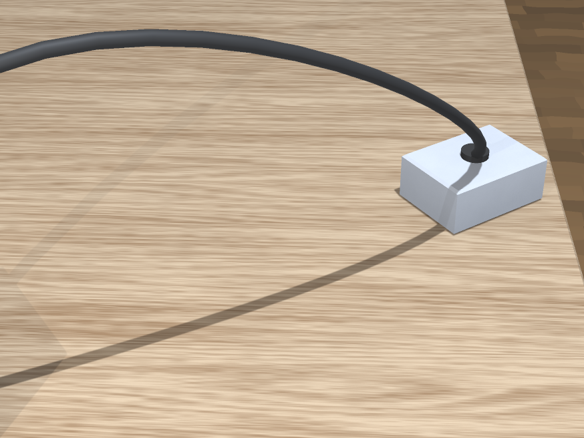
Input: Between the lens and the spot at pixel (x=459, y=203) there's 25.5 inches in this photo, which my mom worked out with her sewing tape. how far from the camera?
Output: 25.5 inches
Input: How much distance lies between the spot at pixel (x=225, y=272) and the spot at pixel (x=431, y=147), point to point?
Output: 6 inches
